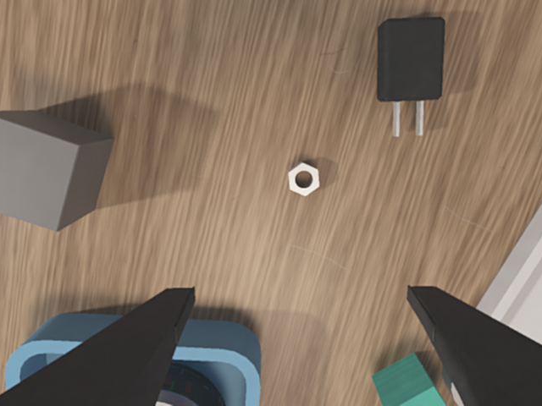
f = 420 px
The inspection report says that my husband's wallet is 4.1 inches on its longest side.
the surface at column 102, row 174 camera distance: 9.2 inches
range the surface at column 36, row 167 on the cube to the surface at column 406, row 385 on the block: 9 inches
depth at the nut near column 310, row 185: 9.1 inches
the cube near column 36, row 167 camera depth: 7.6 inches
